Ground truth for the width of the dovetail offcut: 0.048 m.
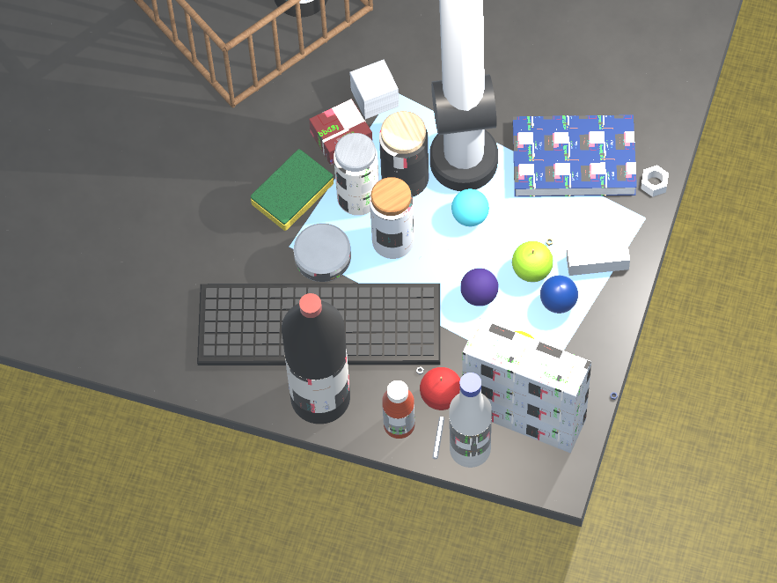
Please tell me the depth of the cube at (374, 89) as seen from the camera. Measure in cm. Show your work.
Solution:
Physical size ≈ 6.6 cm
Opposite edges: (354, 96), (394, 81)
Size in pixels = √((394 - 354)² + (96 - 81)²) = 43 px
Focal length ≈ 2860 px
Distance = focal length · physical size / size in pixels = 2860 · 6.6 / 43 = 439.0 cm
